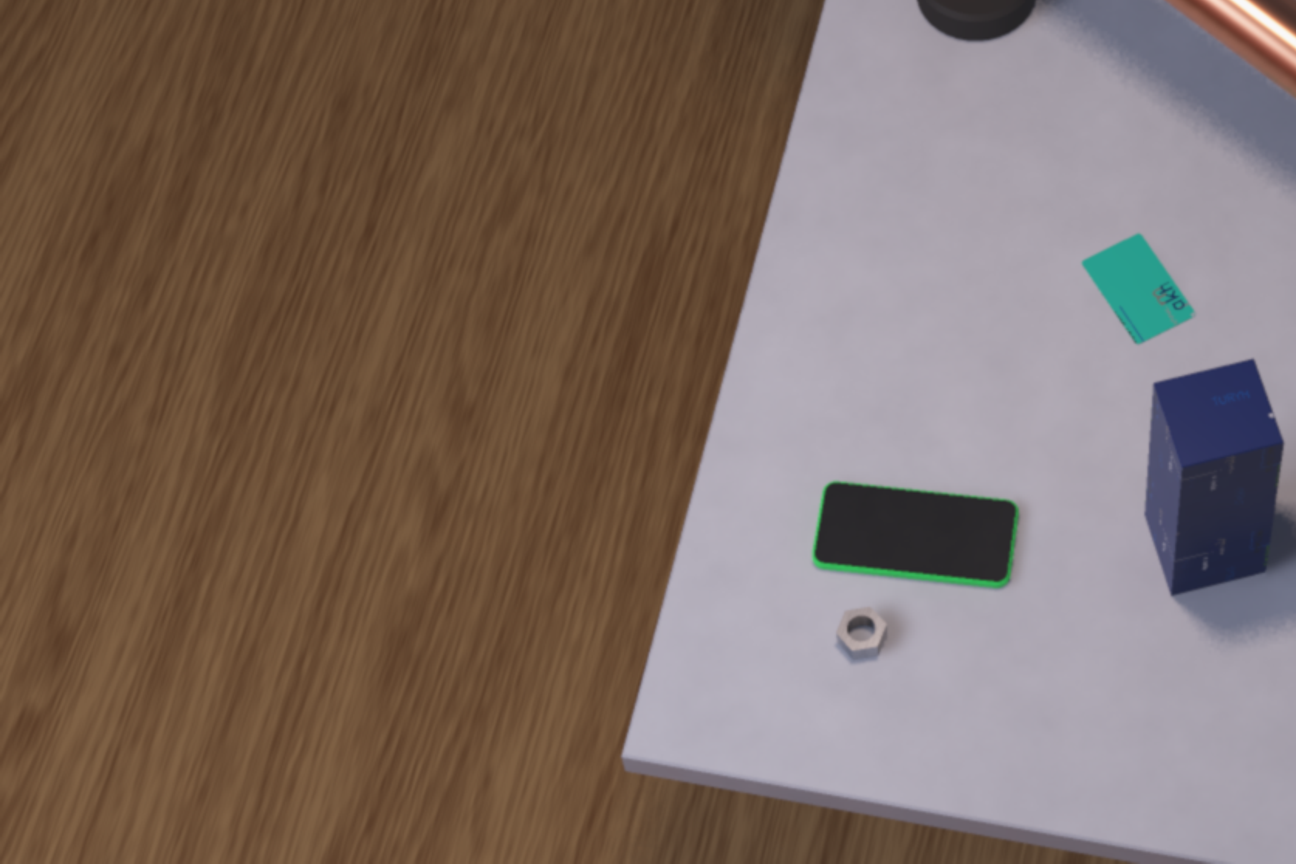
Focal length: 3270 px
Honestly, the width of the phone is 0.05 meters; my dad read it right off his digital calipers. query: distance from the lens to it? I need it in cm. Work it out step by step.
True span ~ 5.0 cm (given)
Endpoints: (910, 579), (920, 489)
Apparent span = sqrt((920 - 910)**2 + (579 - 489)**2) = 91 px
Distance from the camera = focal length * true span / apparent span = 3270 * 5.0 / 91 = 179.7 cm
